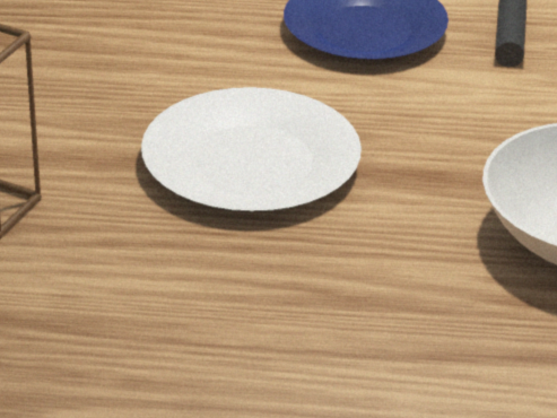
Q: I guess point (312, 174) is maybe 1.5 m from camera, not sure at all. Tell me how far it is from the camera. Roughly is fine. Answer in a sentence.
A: The range from the camera to point (312, 174) is 1.4 m.
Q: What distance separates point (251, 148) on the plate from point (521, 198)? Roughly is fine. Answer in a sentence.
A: From point (251, 148) on the plate to point (521, 198) it is 0.2 m.
